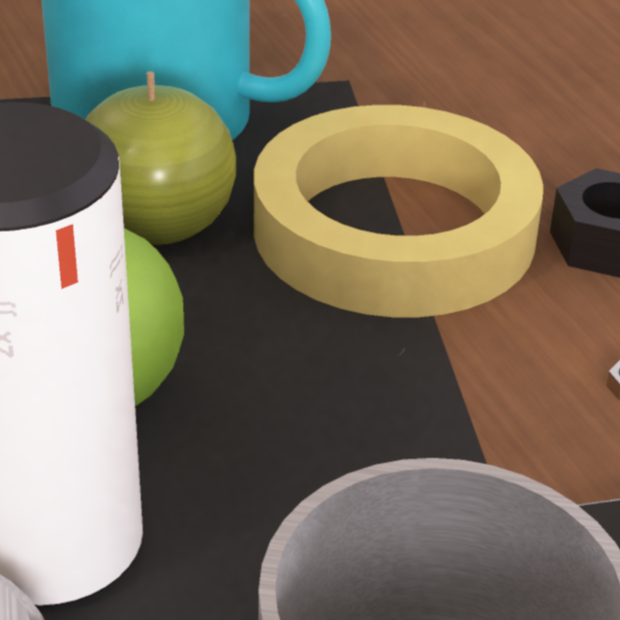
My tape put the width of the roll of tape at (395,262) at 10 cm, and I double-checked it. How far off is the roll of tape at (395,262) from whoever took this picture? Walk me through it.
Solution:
Actual span = 10.0 cm (from the question)
Edges: (254, 210), (540, 210)
Span in pixels = 540 - 254 = 286 px
Focal length ~ 1470 px
Depth = focal length * actual span / span in pixels = 1470 * 10.0 / 286 = 51.4 cm
